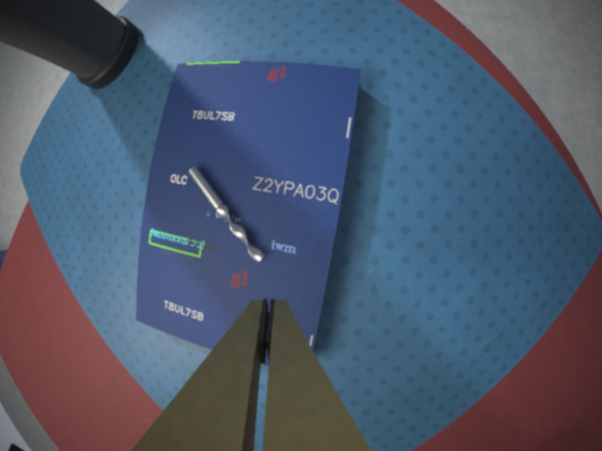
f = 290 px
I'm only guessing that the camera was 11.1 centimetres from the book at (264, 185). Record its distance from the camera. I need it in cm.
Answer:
19.1
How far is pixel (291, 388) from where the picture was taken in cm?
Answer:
7
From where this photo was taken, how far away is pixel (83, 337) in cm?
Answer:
25.7
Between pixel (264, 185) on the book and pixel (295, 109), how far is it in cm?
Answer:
5.7
